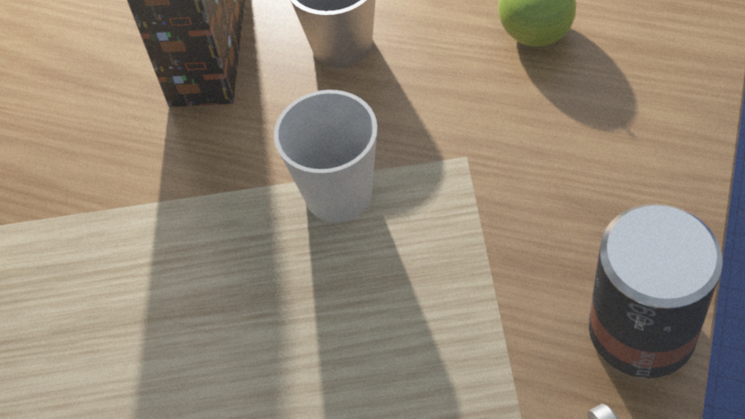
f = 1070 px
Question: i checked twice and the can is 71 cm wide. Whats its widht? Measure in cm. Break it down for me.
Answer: 71 cm can't be right, so I'll go by the picture.
Depth ≈ 66.2 cm
Opposite edges: (596, 272), (708, 309)
Apparent size = √((708 − 596)² + (309 − 272)²) = 118 px
Actual size = depth × apparent size ÷ focal length = 66.2 × 118 ÷ 1070 = 7.3 cm
